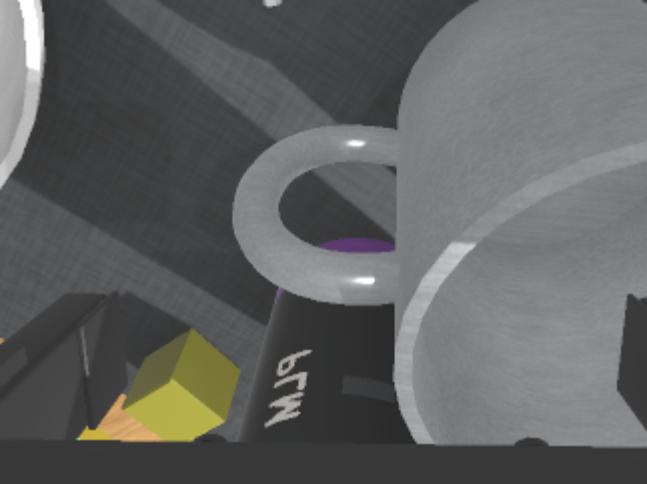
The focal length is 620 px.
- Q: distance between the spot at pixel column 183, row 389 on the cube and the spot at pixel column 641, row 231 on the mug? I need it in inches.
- Around 6.4 inches.
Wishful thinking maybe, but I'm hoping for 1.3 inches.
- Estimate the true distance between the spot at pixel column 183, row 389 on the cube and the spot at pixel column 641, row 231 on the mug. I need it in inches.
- Around 6.4 inches.
